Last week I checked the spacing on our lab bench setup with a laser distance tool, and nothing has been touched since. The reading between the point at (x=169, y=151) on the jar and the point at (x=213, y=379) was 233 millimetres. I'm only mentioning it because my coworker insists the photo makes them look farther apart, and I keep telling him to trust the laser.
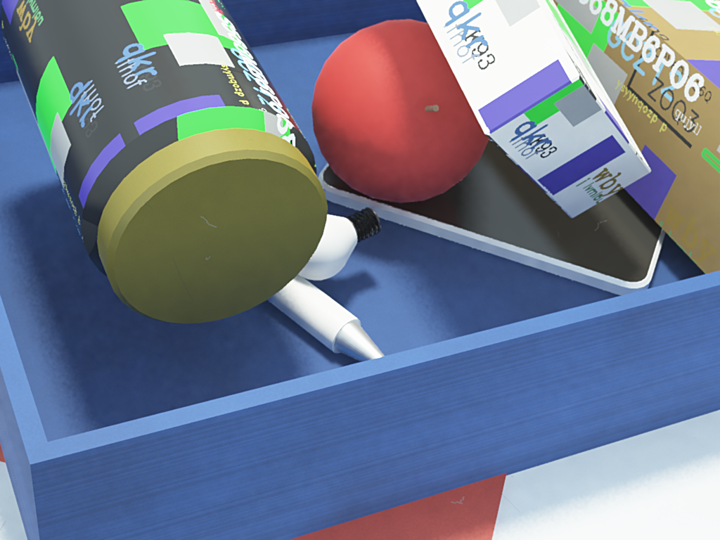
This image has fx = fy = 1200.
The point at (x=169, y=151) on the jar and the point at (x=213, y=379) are 233 millimetres apart.
